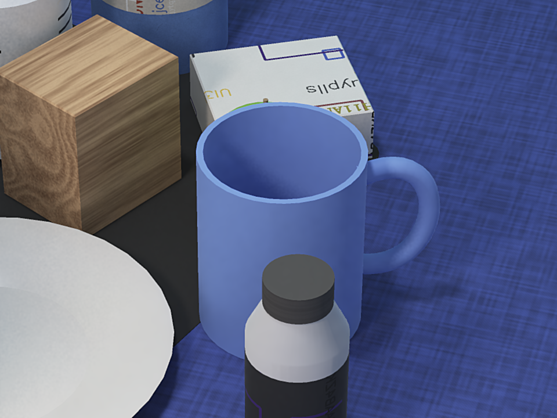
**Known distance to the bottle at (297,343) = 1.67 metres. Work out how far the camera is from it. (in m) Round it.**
1.67 metres

